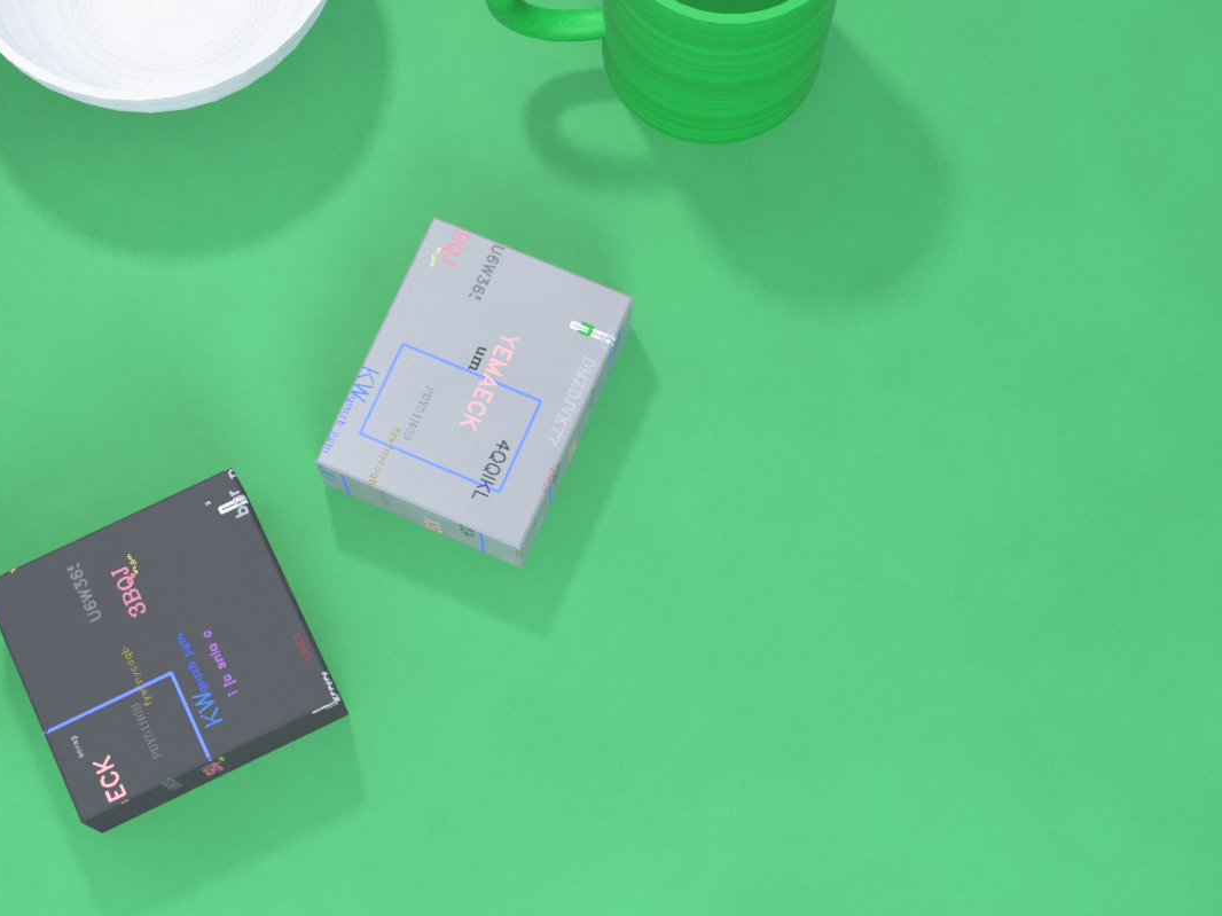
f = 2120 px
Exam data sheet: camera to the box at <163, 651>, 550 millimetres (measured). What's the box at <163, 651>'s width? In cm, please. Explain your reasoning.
Depth = 55.0 cm (as stated)
Edge pixels: (35, 711), (291, 591)
Size in pixels = sqrt((291 - 35)**2 + (711 - 591)**2) = 283 px
True size = depth * size in pixels / focal length = 55.0 * 283 / 2120 = 7.3 cm
